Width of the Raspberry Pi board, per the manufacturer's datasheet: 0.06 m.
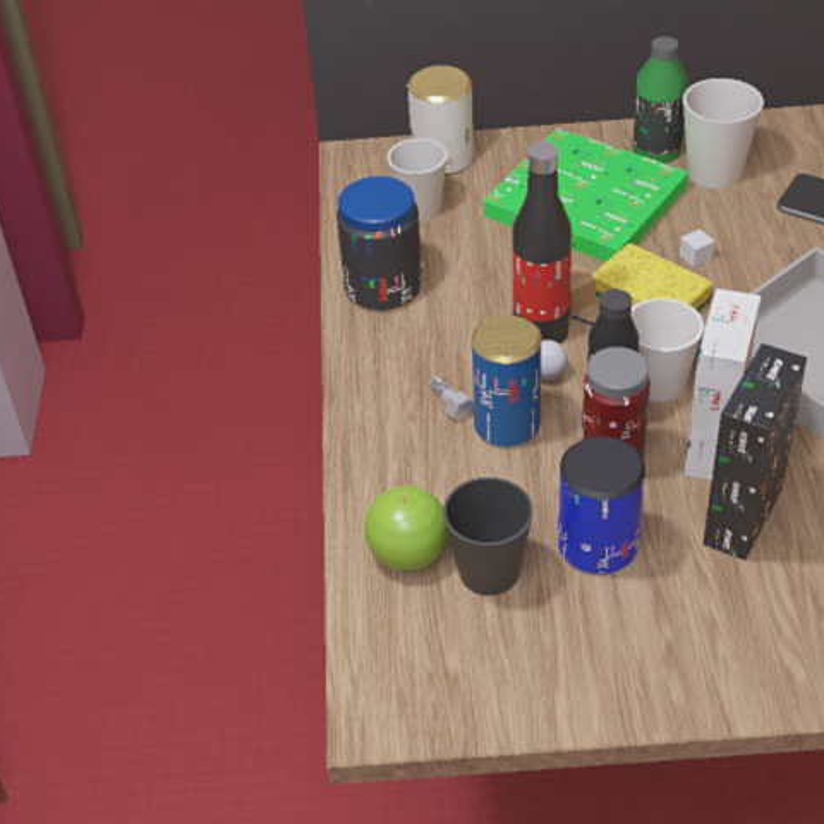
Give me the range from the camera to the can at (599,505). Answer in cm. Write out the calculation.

Actual span ≈ 7.1 cm
Endpoints: (558, 503), (640, 507)
Span in pixels = √((640 − 558)² + (507 − 503)²) = 82 px
Focal length ≈ 1470 px
Depth = focal length × actual span ÷ span in pixels = 1470 × 7.1 ÷ 82 = 127.3 cm
